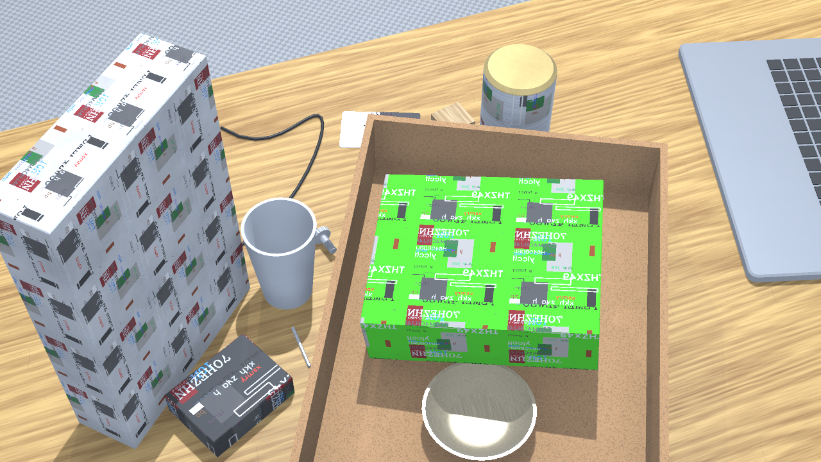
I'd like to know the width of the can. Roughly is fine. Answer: roughly 7 centimeters
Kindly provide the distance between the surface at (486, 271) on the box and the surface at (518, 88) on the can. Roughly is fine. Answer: roughly 22 centimeters
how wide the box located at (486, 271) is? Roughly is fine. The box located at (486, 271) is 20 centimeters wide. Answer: 20 centimeters
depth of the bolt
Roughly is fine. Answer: roughly 110 centimeters
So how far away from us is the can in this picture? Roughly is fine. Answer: roughly 110 centimeters
